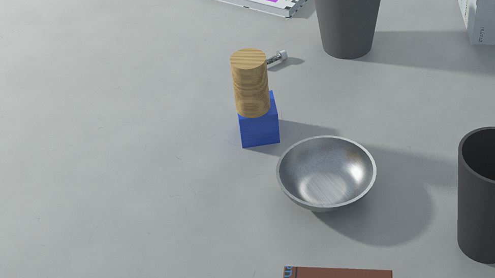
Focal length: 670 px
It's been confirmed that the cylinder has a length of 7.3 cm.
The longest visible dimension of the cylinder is 7.3 cm.
